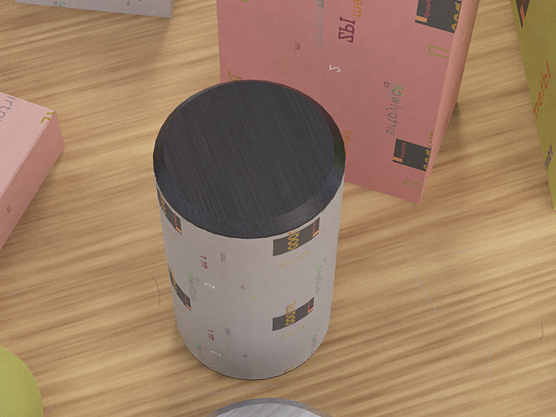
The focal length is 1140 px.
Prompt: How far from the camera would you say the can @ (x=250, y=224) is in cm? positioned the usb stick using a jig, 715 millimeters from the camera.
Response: 37.2cm

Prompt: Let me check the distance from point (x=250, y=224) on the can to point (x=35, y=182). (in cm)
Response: 17.8cm

